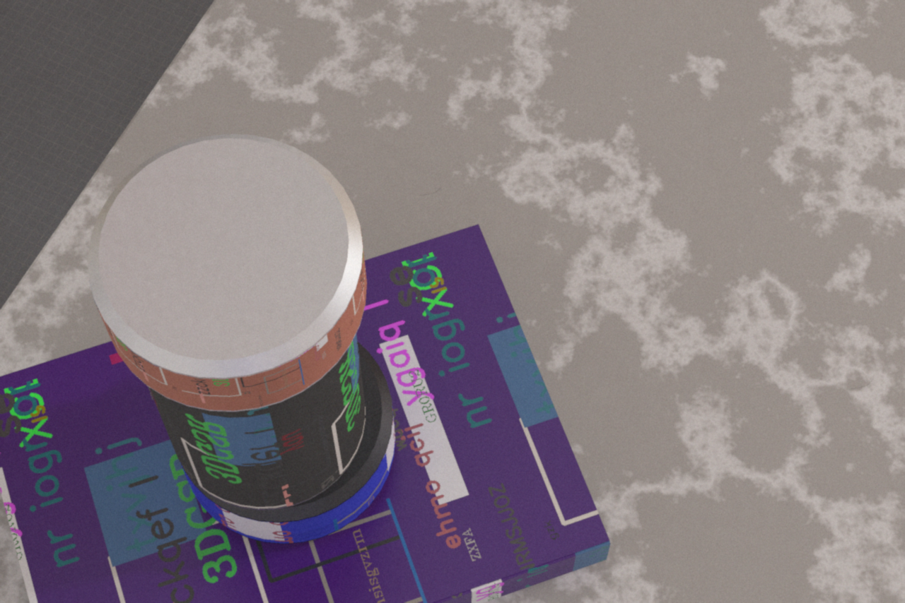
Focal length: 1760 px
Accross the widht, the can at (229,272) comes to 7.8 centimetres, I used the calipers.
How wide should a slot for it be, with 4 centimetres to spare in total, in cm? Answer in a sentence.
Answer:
That comes to 11.8 centimetres.
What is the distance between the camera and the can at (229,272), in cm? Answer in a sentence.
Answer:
The depth is 50 centimetres.
